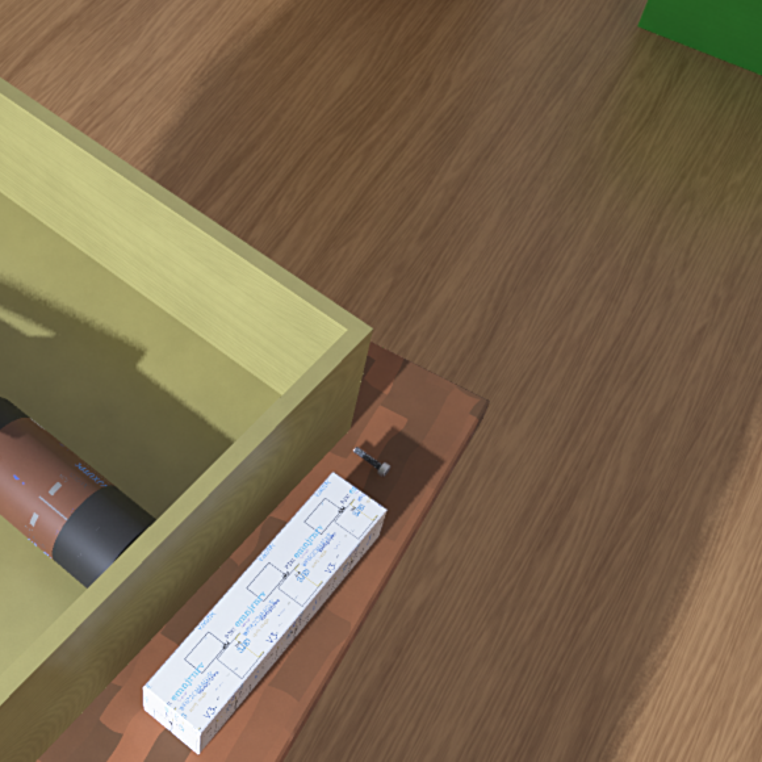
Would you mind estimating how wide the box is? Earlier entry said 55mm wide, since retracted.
roughly 48mm
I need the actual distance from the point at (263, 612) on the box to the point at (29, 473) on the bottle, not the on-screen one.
roughly 167mm
